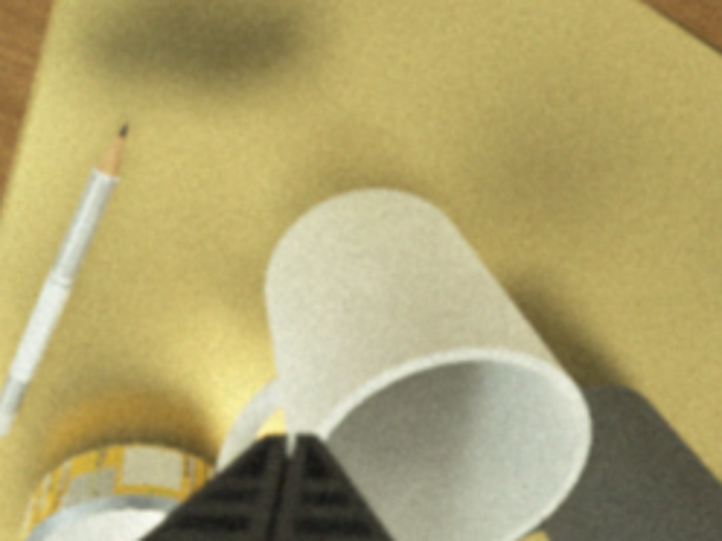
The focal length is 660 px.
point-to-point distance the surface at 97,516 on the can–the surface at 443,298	16 cm
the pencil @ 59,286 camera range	22 cm
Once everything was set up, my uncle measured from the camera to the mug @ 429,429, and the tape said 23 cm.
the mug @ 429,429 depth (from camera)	23 cm
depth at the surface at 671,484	25 cm
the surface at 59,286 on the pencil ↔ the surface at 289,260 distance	8 cm
